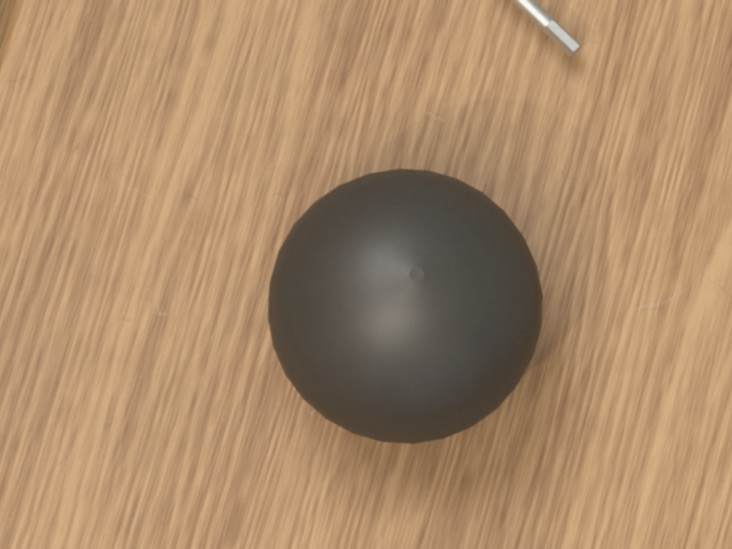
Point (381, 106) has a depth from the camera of 82.6 centimetres.
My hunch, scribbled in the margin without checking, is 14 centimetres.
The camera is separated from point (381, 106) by 82.6 centimetres.
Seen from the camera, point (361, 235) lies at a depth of 75.3 centimetres.
